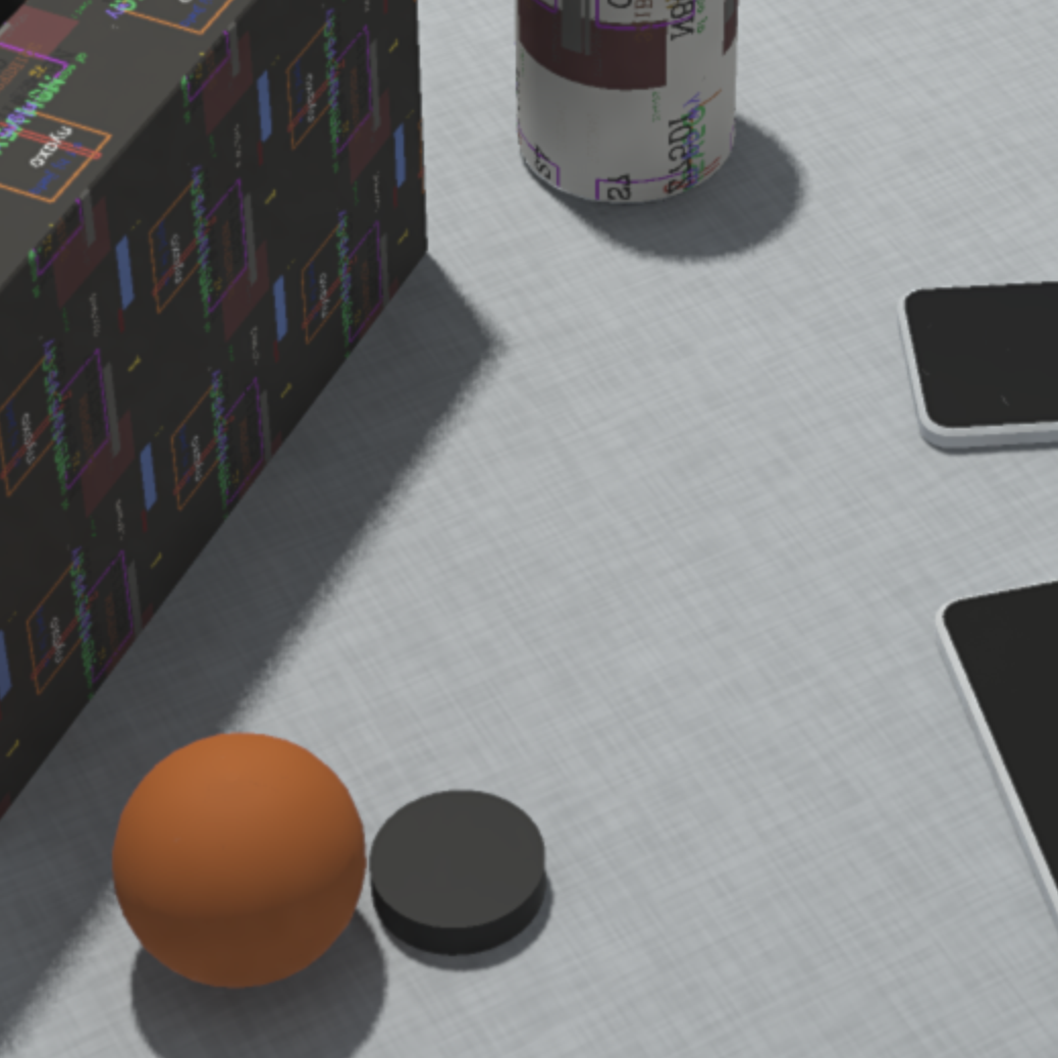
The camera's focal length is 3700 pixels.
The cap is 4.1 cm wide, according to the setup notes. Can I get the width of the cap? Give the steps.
Actual span = 4.1 cm (as stated)
There's nothing to calculate: the width is 4.1 cm.
